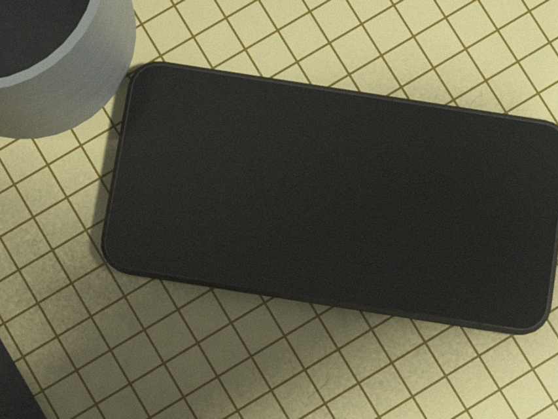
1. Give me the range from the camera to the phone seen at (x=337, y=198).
About 45 cm.
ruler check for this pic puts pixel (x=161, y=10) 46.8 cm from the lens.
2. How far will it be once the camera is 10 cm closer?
36.8 cm.
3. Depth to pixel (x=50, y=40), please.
About 46.3 cm.
